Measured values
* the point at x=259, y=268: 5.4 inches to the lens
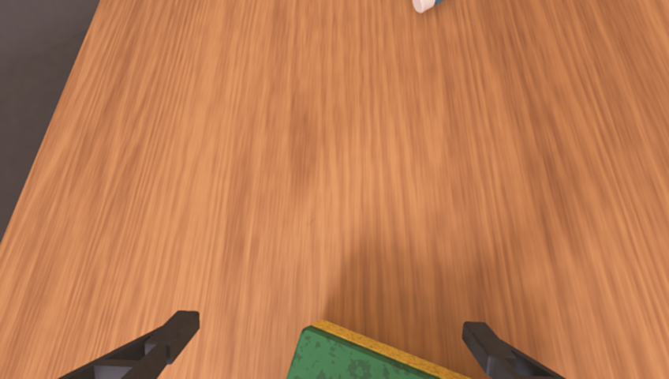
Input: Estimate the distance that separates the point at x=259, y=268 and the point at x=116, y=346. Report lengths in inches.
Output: 3.3 inches
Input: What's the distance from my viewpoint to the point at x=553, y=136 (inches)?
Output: 5 inches
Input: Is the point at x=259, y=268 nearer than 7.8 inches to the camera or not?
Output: Yes
